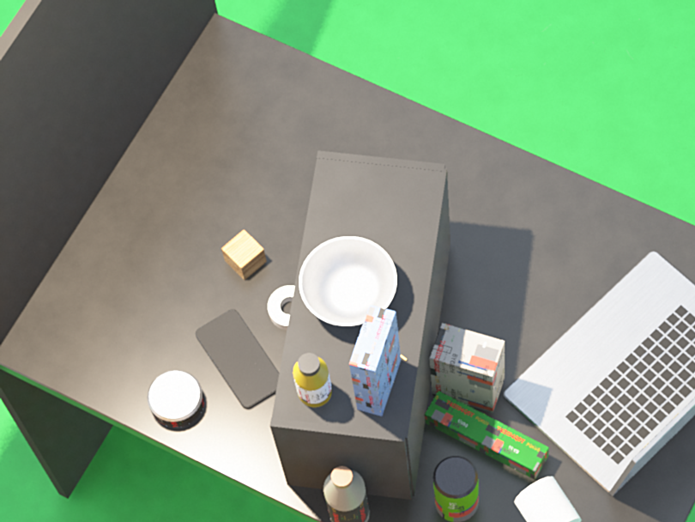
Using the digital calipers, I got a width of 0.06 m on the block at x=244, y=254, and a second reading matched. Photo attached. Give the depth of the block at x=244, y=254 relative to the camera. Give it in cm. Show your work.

Real size ≈ 6.0 cm (given)
Opposite edges: (230, 266), (257, 243)
Size in pixels = √((257 - 230)² + (266 - 243)²) = 35 px
Focal length ≈ 2060 px
Distance = focal length · real size / size in pixels = 2060 · 6.0 / 35 = 353.1 cm
